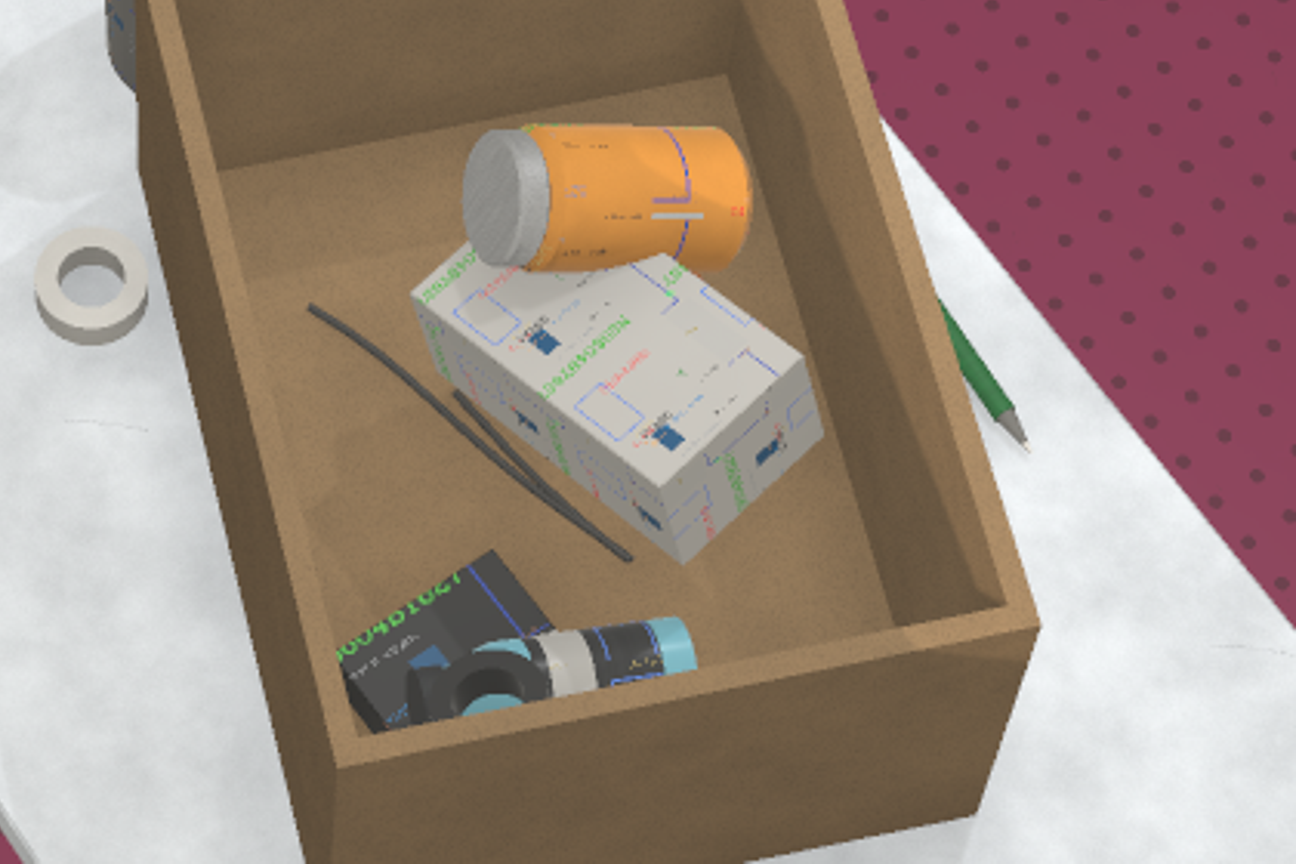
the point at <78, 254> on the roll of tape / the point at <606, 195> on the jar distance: 1 ft
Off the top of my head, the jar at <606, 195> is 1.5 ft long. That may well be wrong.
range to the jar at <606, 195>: 8 ft
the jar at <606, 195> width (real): 0.2 ft
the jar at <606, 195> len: 0.4 ft
